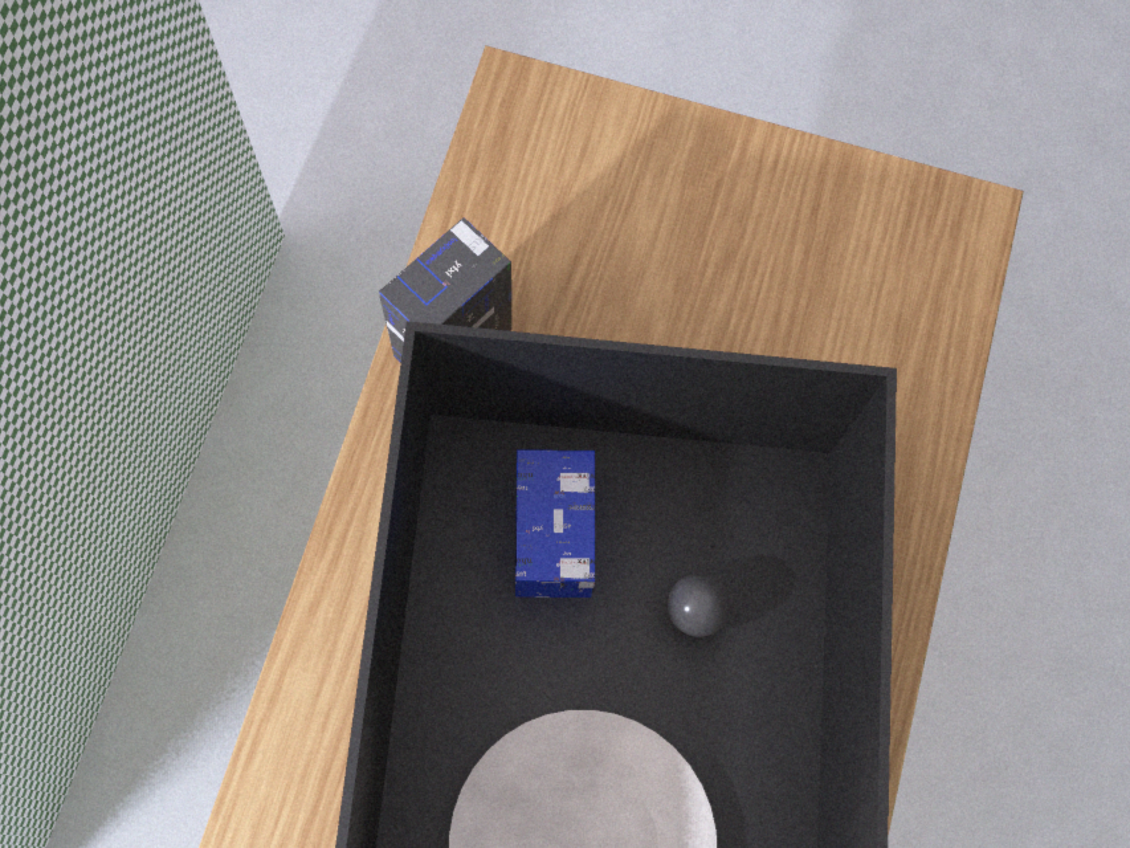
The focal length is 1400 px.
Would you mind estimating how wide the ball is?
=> 0.2 ft.
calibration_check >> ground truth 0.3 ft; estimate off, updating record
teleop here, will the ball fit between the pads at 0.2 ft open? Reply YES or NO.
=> NO.
